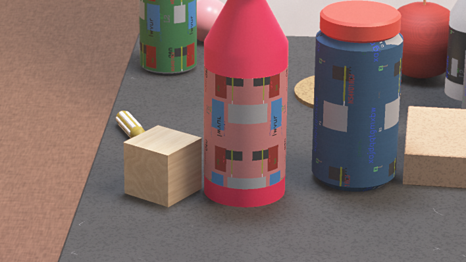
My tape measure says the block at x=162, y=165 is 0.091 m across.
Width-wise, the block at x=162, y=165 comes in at 0.091 m.
